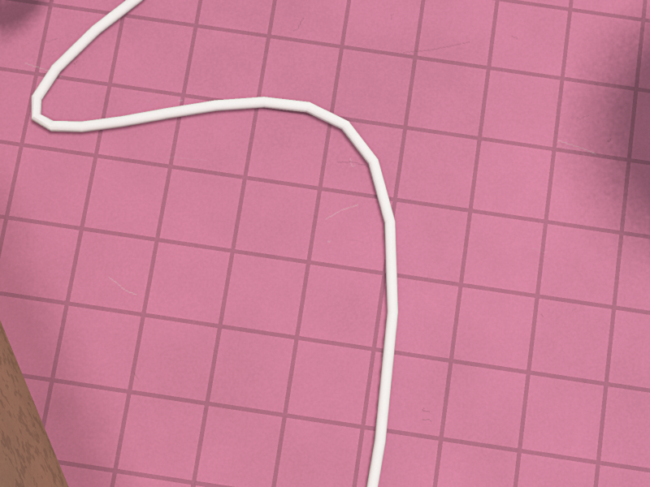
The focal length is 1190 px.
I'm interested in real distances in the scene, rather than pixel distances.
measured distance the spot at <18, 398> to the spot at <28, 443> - 1.6 centimeters
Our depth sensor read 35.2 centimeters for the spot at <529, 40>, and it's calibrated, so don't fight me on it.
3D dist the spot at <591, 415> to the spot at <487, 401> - 2.9 centimeters
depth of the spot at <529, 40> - 35.2 centimeters
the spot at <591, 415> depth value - 33 centimeters
